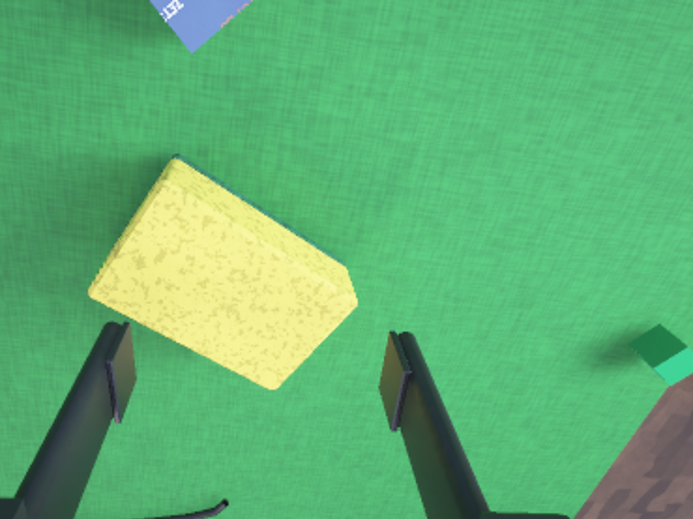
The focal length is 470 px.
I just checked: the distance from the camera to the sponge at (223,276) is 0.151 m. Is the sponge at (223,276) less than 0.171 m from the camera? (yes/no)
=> yes
